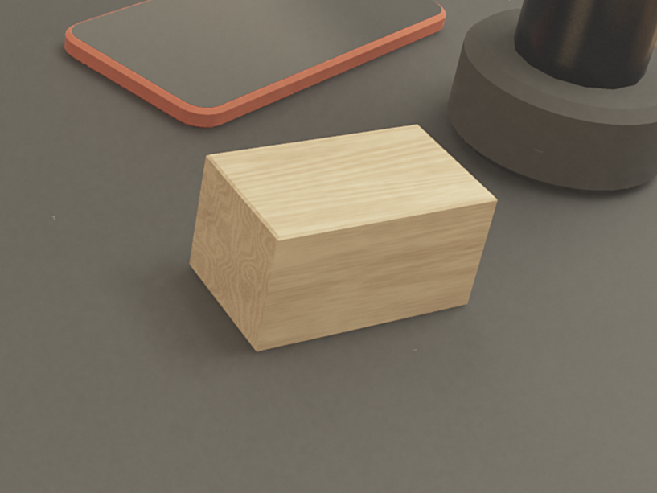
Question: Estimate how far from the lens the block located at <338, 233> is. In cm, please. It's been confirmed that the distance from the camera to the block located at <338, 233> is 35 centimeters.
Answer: 35 centimeters

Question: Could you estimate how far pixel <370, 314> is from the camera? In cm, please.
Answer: 37.4 centimeters

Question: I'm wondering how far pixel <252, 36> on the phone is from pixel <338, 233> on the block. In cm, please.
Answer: 15.3 centimeters

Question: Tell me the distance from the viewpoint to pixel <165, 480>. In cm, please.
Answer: 31.8 centimeters

